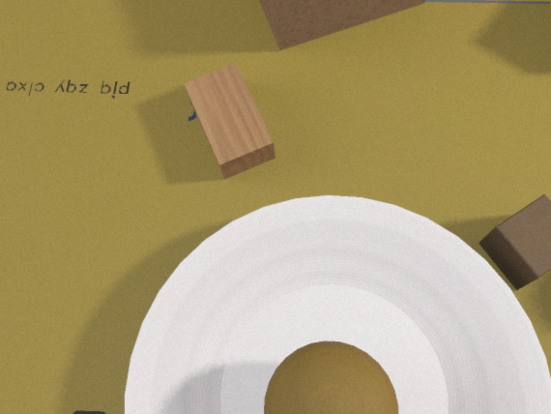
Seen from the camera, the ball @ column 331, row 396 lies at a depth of 220 mm.
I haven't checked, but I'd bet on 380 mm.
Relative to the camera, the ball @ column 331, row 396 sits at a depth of 220 mm.
